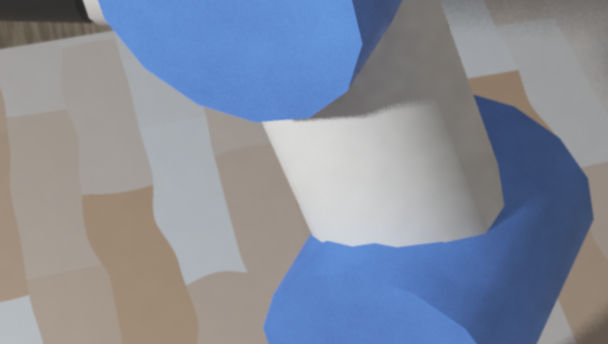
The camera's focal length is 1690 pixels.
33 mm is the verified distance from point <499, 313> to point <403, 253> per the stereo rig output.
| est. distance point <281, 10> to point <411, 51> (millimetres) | 50 |
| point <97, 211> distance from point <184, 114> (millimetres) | 74 |
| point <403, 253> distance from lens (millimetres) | 484 |
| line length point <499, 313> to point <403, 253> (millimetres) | 33 |
